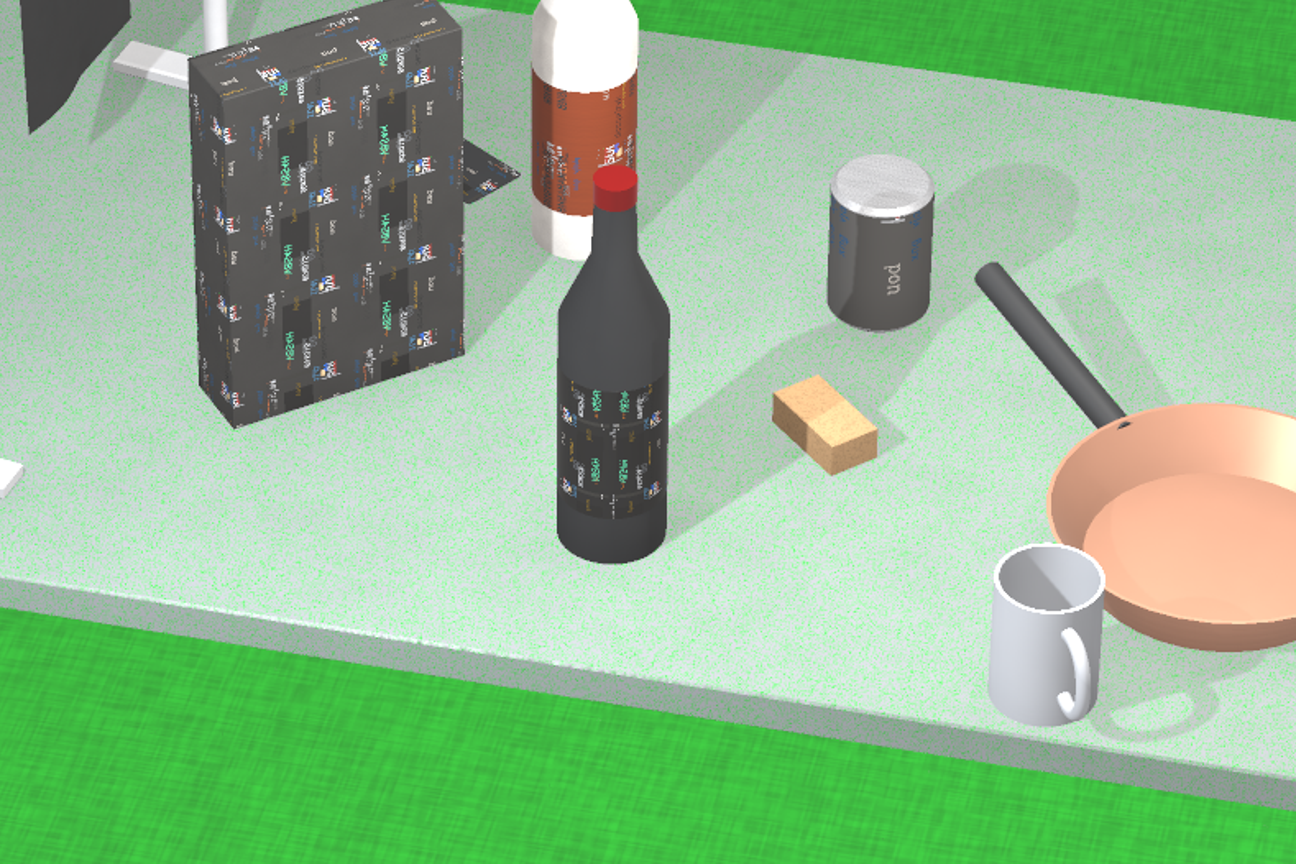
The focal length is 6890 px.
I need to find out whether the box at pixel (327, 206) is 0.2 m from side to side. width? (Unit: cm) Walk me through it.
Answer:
Depth ≈ 480.0 cm
Edges: (193, 213), (462, 203)
Size in pixels = √((462 - 193)² + (213 - 203)²) = 269 px
Actual size = depth · size in pixels / focal length = 480.0 · 269 / 6890 = 18.7 cm
